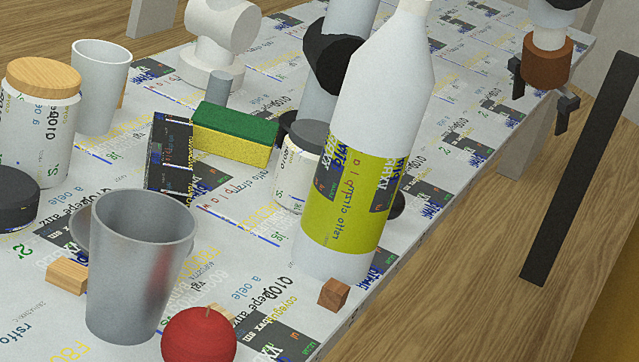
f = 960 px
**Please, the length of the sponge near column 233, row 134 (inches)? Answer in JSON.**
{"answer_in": 4.1}

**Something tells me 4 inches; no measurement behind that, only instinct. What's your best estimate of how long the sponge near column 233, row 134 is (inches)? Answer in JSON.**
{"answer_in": 4.1}

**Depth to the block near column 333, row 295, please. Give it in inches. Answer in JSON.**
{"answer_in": 38.1}

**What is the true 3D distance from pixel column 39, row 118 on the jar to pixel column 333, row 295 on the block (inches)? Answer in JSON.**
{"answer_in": 13.7}

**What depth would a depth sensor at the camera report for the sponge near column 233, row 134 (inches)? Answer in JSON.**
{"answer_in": 47.3}

